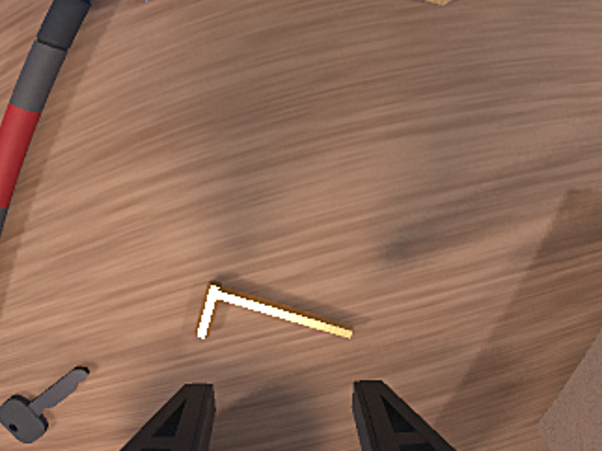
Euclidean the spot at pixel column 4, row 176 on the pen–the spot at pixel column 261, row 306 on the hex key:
0.081 m
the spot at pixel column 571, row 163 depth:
0.117 m
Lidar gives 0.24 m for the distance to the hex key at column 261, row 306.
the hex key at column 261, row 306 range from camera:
0.24 m
